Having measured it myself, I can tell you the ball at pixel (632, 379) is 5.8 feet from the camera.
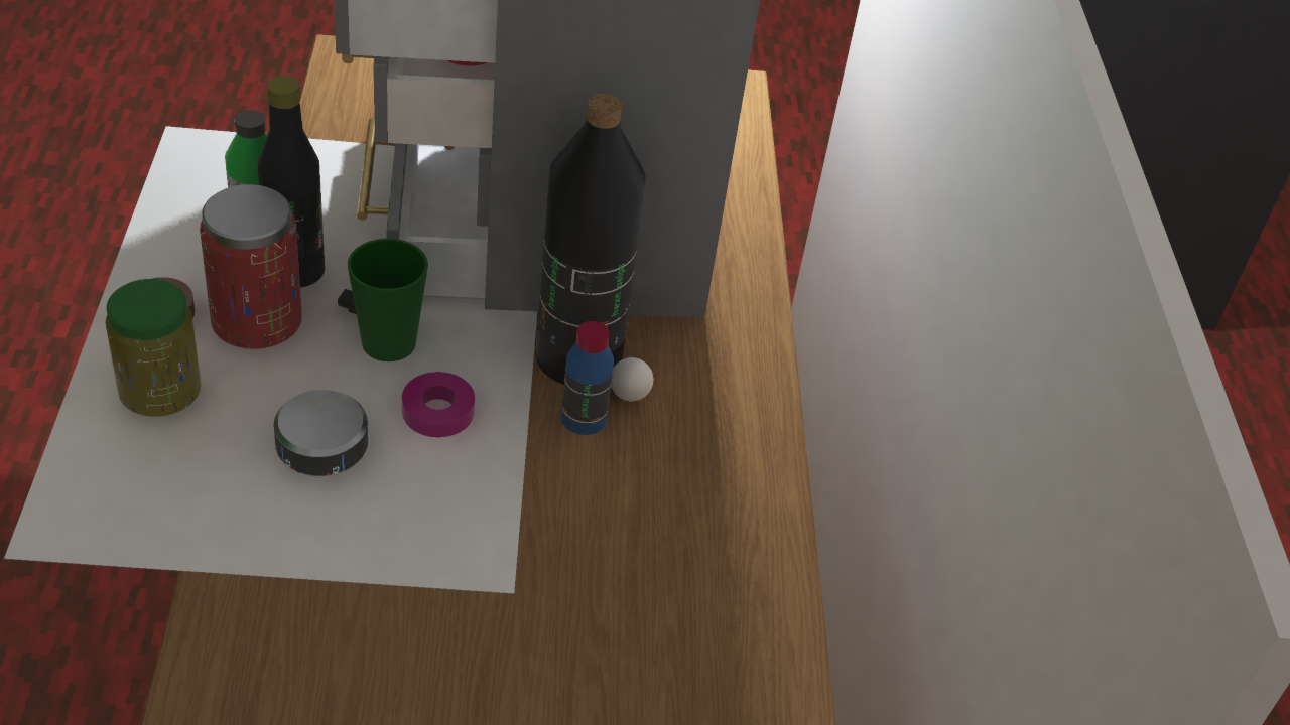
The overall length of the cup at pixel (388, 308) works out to 0.4 feet.
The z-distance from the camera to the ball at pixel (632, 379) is 5.8 feet.
